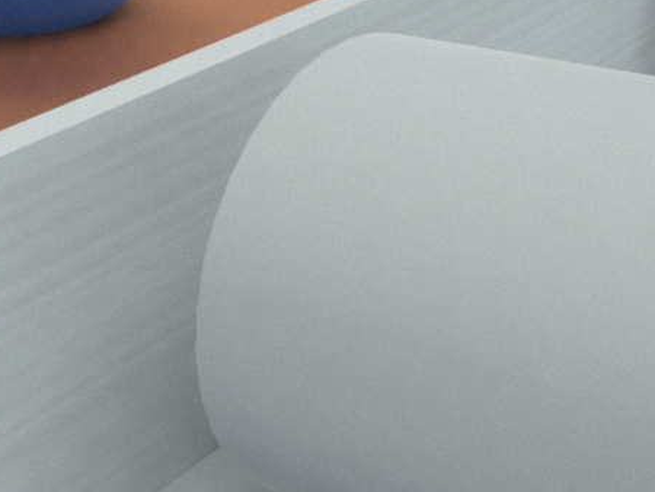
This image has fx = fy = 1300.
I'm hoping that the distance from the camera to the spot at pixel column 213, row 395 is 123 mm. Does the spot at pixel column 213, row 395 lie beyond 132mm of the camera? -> Yes
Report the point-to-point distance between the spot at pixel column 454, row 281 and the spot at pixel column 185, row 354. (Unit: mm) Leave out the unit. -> 84
